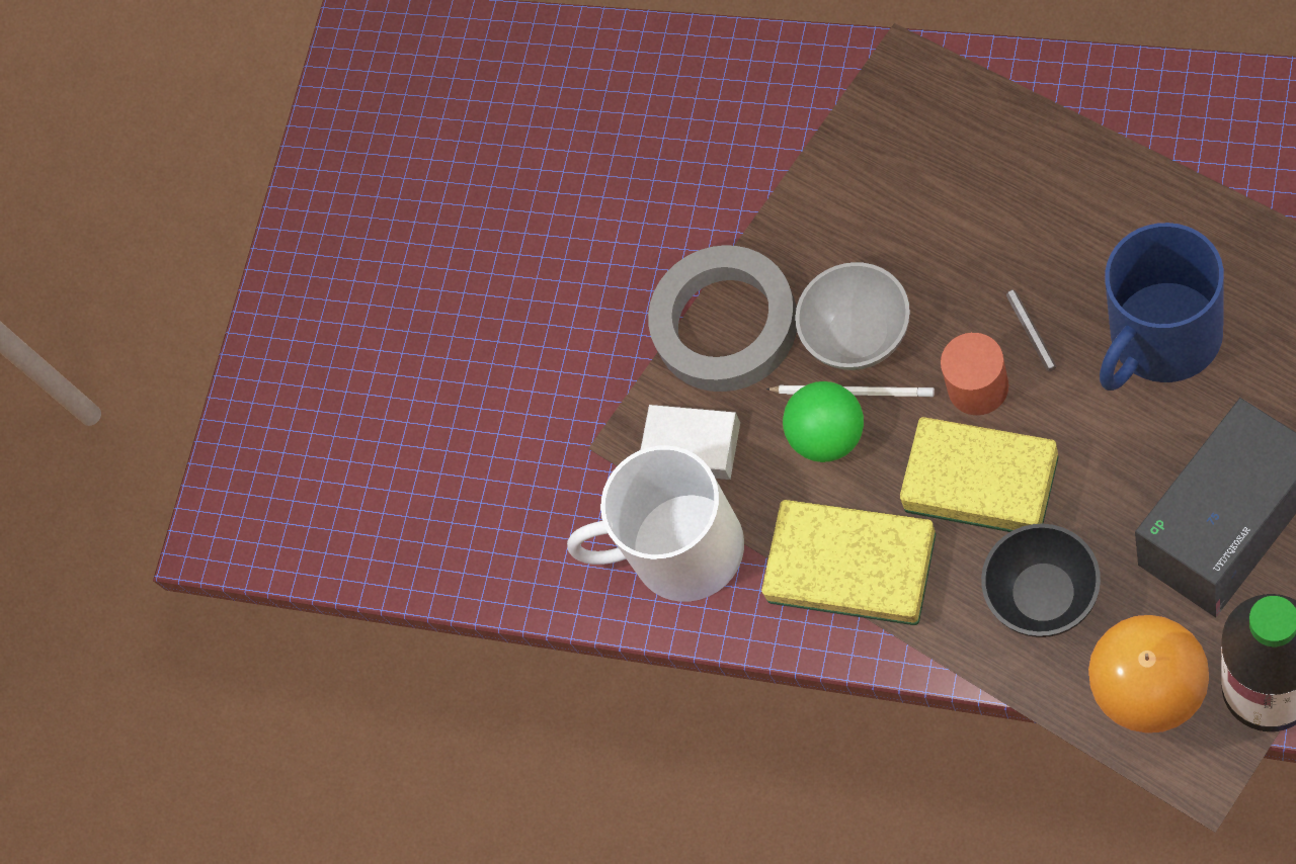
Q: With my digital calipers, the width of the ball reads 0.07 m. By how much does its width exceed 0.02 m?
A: 0.05 m
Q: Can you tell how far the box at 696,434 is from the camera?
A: 2.13 m
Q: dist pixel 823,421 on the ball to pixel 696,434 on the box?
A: 0.13 m
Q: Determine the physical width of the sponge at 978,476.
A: 0.09 m
